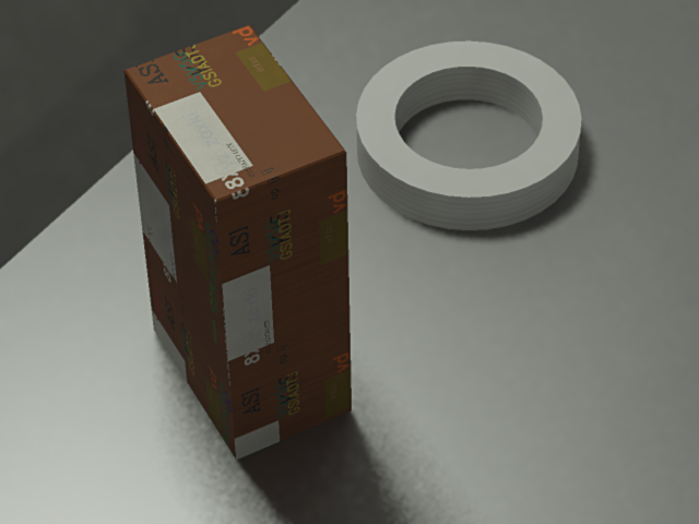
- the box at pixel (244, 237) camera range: 0.973 metres
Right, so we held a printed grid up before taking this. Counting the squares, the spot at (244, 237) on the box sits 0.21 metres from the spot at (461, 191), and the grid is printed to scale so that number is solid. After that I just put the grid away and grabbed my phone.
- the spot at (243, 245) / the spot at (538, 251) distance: 0.231 metres
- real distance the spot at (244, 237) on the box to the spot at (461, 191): 0.21 metres
